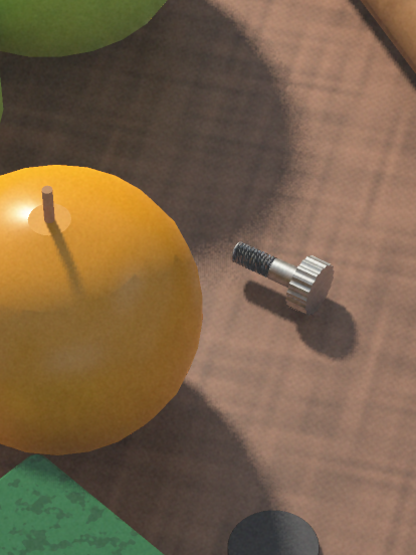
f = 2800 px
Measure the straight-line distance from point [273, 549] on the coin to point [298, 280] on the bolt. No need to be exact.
Approx. 8cm
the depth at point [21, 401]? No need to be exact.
Approx. 65cm
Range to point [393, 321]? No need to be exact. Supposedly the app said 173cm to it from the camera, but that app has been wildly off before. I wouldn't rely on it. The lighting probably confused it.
Approx. 71cm
